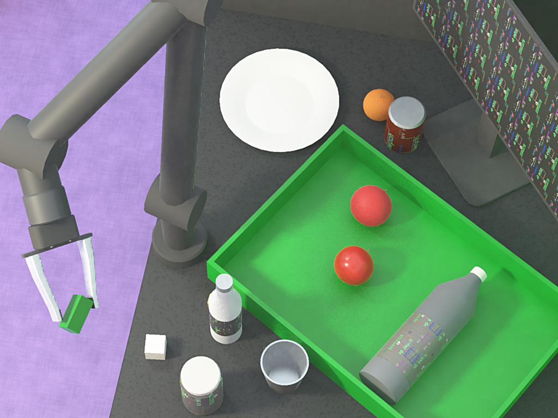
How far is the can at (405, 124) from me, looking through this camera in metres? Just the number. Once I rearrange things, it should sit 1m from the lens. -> 2.78
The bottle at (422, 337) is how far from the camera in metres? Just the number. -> 2.61
